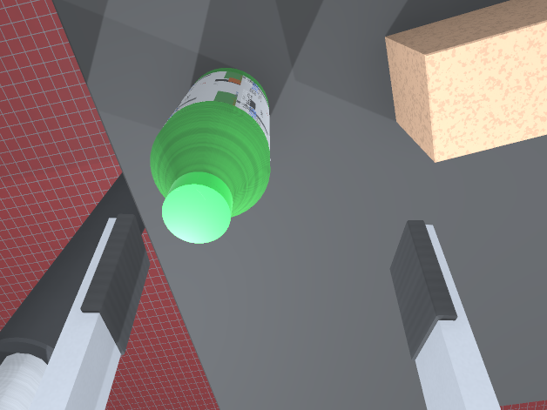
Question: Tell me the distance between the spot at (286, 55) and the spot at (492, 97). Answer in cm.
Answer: 14.6

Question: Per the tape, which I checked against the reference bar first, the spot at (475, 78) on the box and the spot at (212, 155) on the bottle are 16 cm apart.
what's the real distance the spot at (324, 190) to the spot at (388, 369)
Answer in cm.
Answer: 25.7

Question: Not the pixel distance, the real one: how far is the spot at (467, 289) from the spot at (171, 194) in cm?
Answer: 36.7

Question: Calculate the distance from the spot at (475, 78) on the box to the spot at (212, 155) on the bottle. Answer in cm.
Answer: 16

